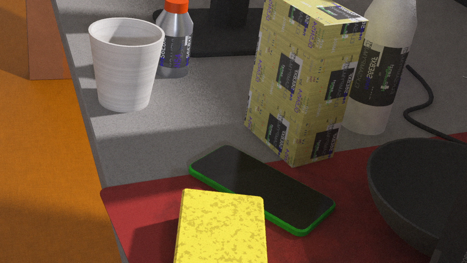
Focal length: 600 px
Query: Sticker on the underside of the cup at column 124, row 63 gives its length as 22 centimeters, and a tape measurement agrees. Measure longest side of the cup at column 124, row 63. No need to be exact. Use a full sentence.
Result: The true length of the cup at column 124, row 63, not its pixel size, is 22 centimeters.
